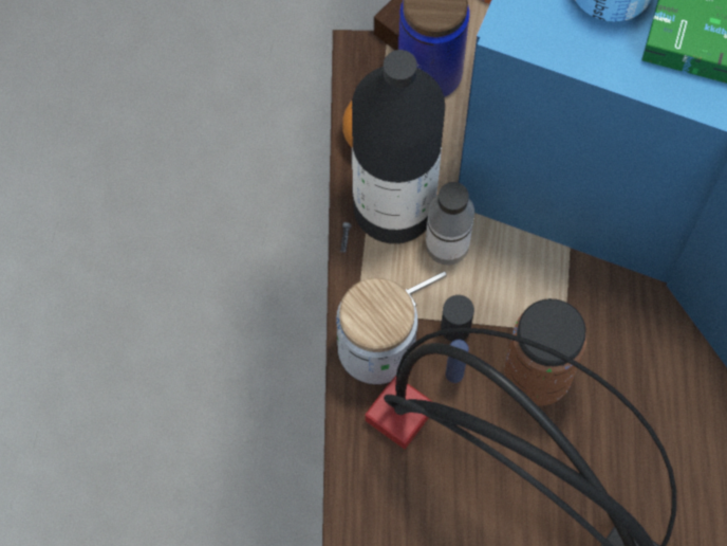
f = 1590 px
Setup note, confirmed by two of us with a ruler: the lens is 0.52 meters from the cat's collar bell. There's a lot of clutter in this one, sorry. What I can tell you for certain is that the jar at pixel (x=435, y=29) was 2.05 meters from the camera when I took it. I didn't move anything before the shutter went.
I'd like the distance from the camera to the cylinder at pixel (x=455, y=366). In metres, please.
2.01 meters

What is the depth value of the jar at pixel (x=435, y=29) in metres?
2.05 meters

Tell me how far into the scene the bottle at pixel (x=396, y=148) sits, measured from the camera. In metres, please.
1.87 meters

